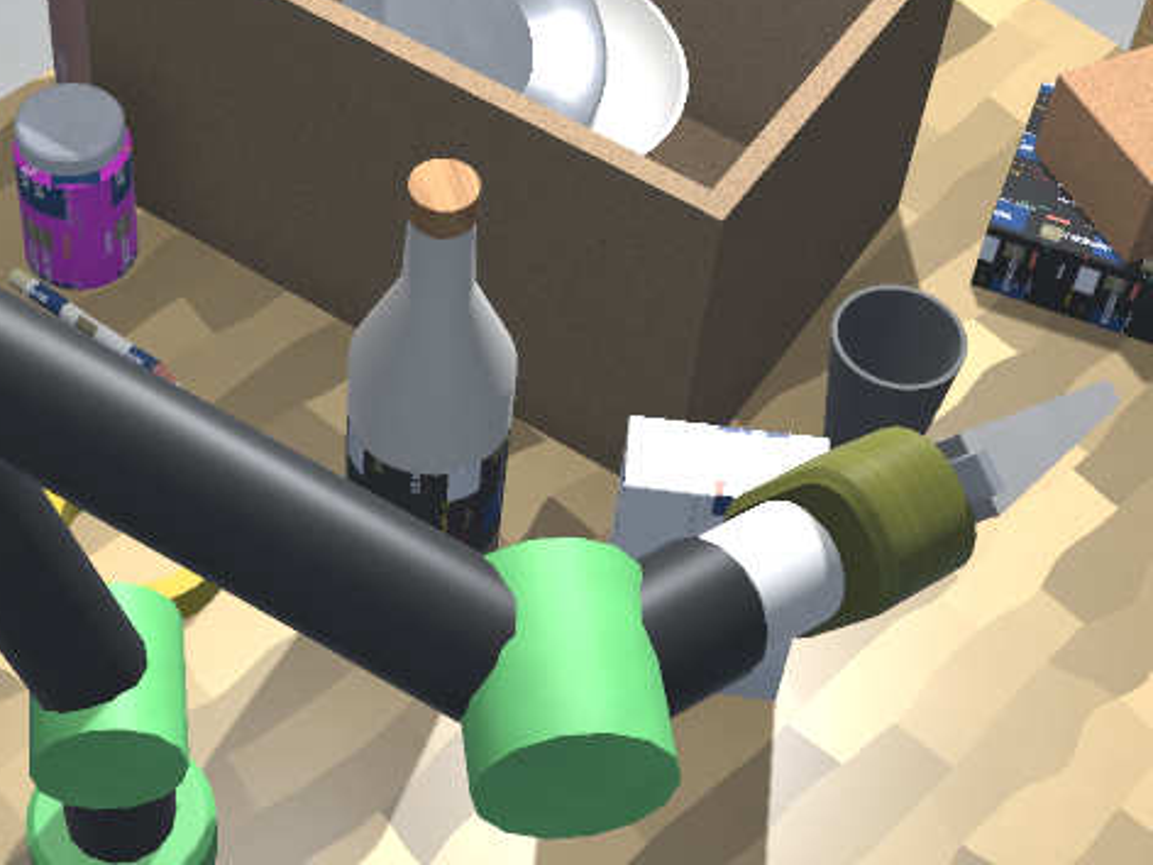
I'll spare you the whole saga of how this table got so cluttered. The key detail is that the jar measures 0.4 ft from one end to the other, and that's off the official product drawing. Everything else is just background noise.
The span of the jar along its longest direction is 0.4 ft.
